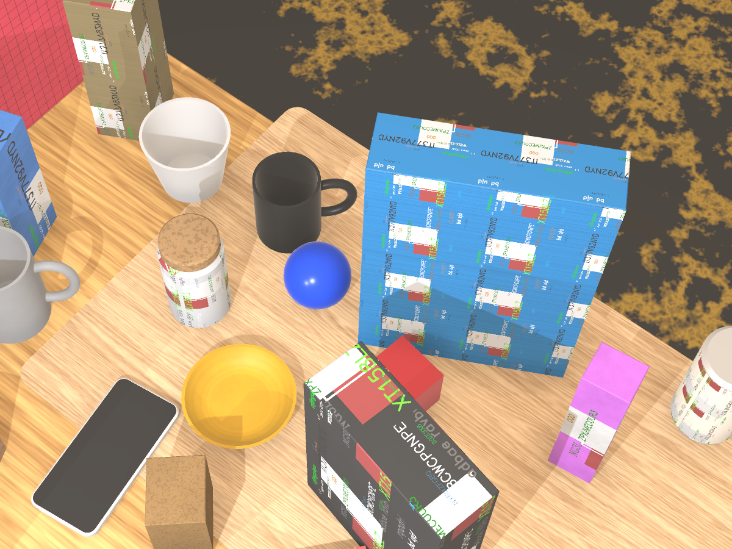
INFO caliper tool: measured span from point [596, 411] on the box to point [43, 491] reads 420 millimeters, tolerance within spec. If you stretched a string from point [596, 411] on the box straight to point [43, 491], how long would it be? 420 millimeters.
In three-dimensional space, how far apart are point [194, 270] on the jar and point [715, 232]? 984 millimeters.
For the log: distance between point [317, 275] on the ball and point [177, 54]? 946 millimeters.
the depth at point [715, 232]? 1714 millimeters.
